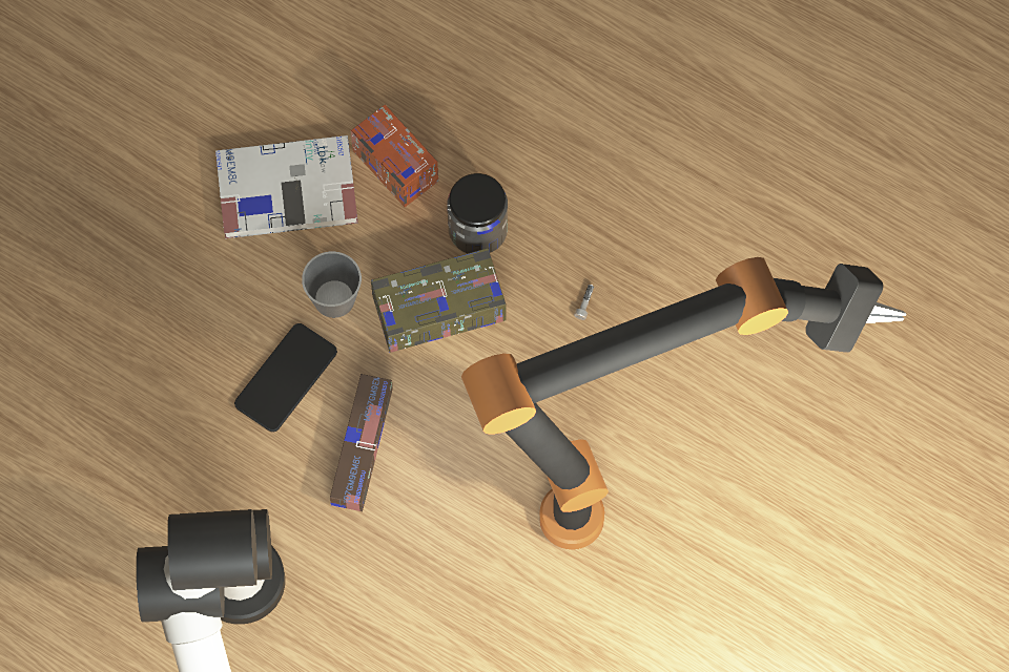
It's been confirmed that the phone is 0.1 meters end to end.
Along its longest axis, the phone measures 0.1 meters.
